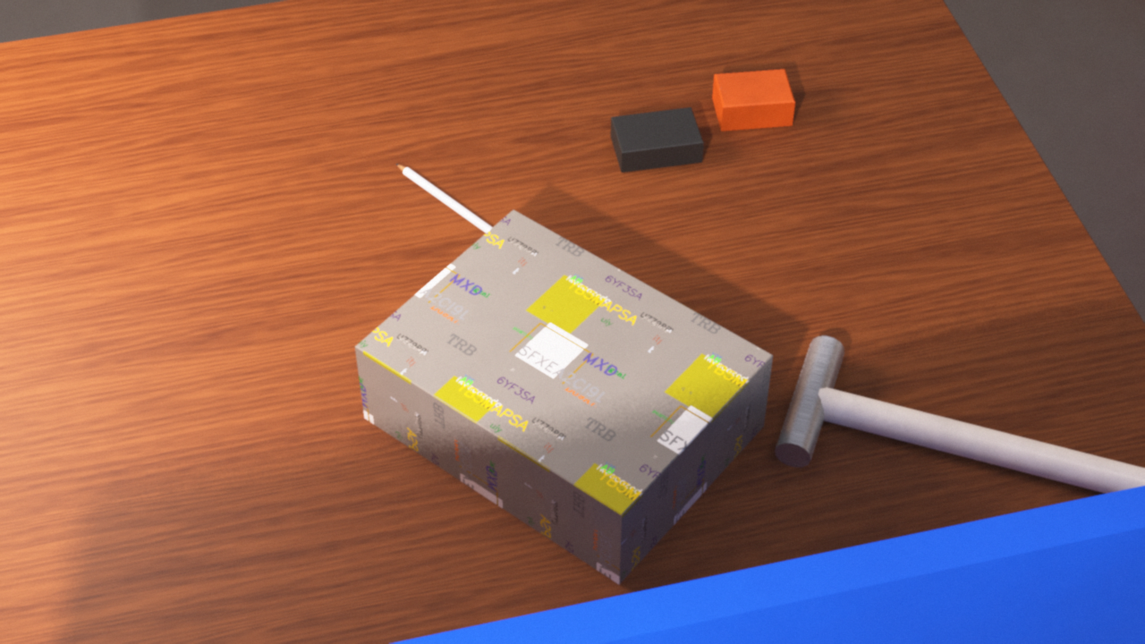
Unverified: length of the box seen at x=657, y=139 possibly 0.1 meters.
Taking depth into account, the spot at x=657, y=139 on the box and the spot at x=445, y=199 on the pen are 0.19 meters apart.
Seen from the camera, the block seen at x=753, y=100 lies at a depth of 1.53 meters.
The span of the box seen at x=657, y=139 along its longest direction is 0.08 meters.
